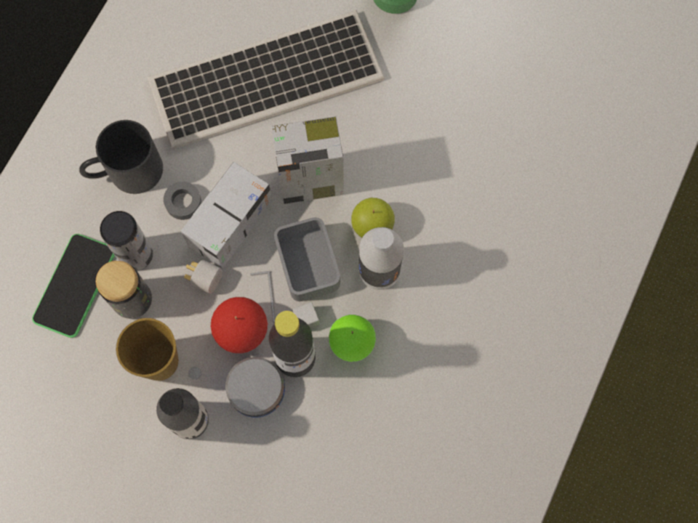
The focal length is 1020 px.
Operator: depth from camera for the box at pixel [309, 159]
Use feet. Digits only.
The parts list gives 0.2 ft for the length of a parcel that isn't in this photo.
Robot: 4.7
